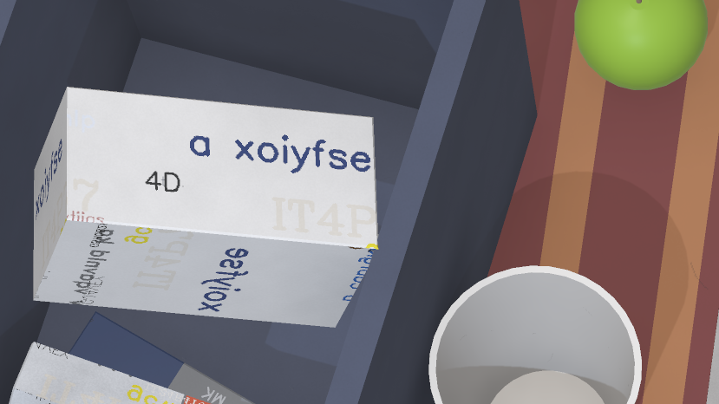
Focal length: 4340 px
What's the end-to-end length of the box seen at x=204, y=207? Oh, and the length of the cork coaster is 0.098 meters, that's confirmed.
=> ~0.14 meters
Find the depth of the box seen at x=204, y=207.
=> ~1.73 meters
